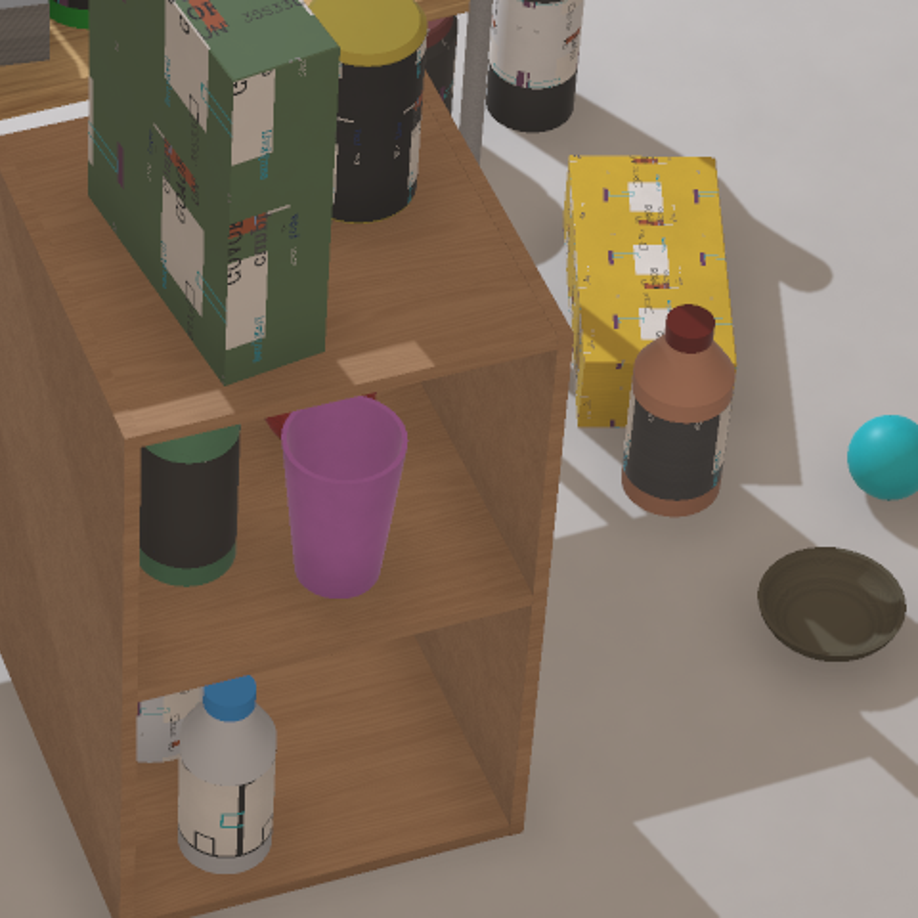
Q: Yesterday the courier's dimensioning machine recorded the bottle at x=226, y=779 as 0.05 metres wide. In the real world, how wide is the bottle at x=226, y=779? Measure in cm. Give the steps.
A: Real span = 5.0 cm (your figure)
So the width is 5.0 cm.
